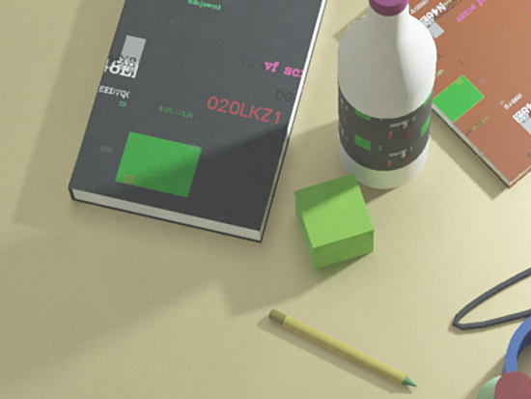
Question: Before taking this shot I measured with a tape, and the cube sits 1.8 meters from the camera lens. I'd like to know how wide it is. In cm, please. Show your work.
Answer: Depth = 180.0 cm (your figure)
Edge pixels: (301, 231), (365, 210)
Span in pixels = sqrt((365 - 301)^2 + (231 - 210)^2) = 67 px
Focal length: about 2180 px
True span = depth * span in pixels / focal length = 180.0 * 67 / 2180 = 5.5 cm
